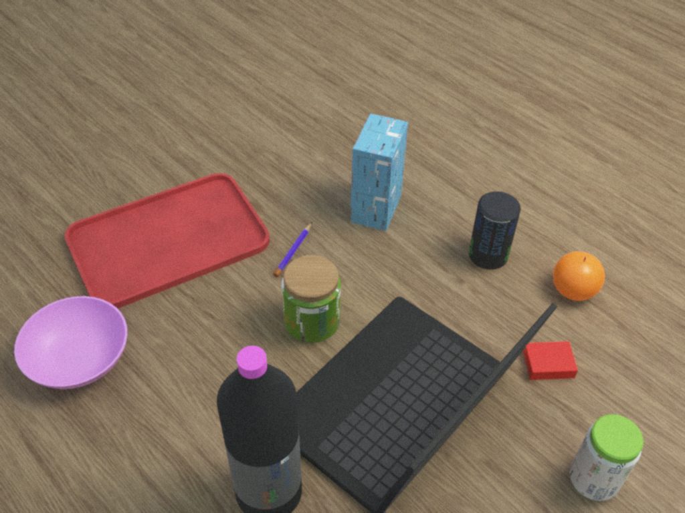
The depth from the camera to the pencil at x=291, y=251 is 1.318 meters.
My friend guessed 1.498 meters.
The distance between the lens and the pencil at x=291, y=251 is 1.318 meters.
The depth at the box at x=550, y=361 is 1.167 meters.
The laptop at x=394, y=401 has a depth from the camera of 1.13 meters.
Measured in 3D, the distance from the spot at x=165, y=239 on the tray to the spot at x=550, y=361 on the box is 0.651 meters.
